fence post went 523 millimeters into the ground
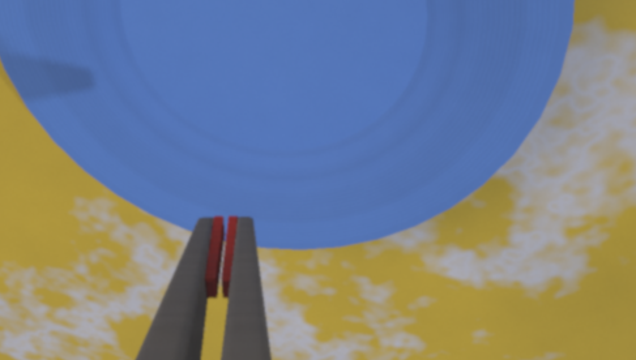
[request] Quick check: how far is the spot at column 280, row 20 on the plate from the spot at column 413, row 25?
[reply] Approximately 39 millimeters.
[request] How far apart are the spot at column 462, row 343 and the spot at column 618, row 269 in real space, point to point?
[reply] Approximately 74 millimeters.
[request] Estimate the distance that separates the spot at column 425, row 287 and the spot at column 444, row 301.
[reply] Approximately 12 millimeters.
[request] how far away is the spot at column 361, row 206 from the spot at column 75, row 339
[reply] Approximately 183 millimeters.
